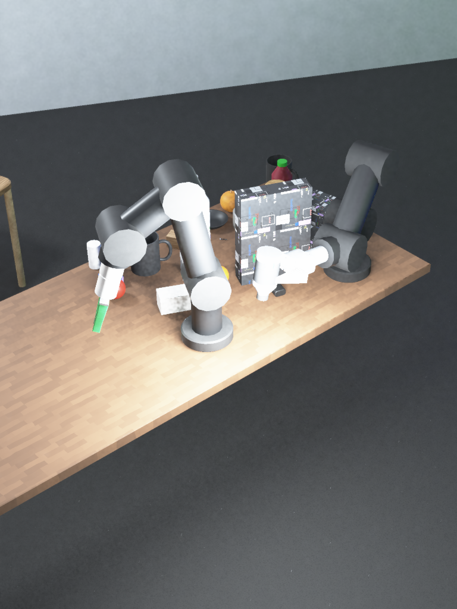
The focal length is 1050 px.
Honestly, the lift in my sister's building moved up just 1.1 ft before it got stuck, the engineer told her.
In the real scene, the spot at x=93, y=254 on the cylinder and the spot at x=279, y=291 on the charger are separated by 1.8 ft, point to point.
